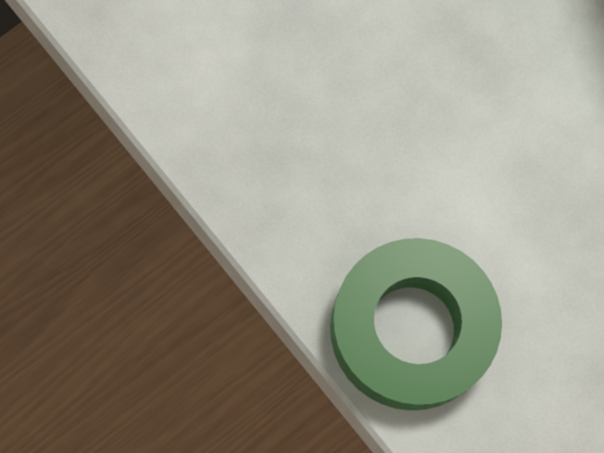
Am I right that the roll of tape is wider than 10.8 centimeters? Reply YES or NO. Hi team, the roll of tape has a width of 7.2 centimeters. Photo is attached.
NO.

